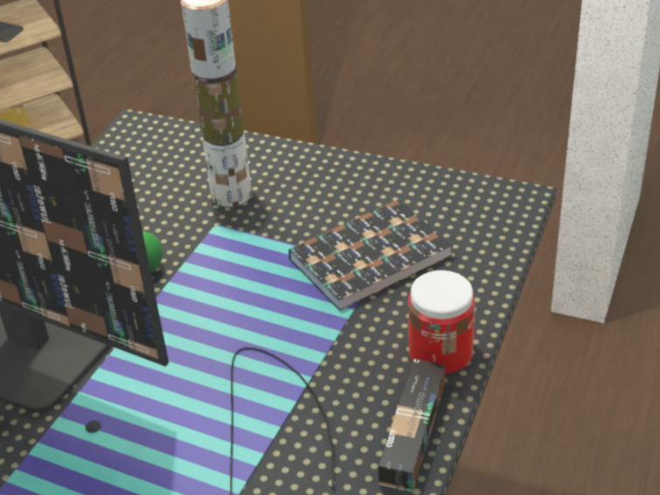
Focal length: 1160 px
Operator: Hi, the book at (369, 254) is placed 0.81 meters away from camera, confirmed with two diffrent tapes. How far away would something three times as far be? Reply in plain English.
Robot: That would be 2.43 meters.
